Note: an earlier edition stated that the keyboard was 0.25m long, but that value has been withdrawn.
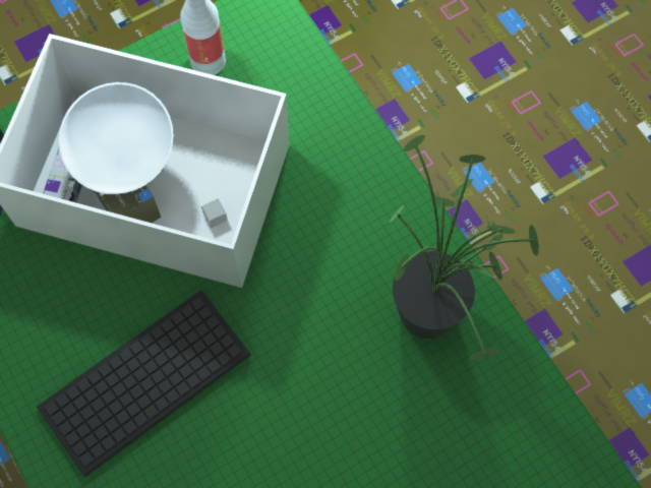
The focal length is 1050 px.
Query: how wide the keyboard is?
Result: About 0.13m.
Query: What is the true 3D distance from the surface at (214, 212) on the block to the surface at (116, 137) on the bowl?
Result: approx 0.19m
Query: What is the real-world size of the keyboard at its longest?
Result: I make the keyboard about 0.3m.
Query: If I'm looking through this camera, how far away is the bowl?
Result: About 1.63m from the camera.
